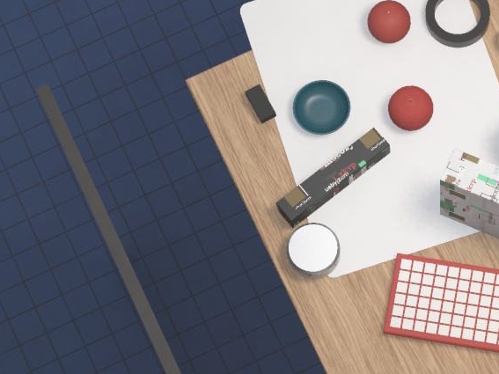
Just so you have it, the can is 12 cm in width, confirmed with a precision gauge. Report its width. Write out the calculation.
Actual size = 12.0 cm (your figure)
Answer: 12.0 cm
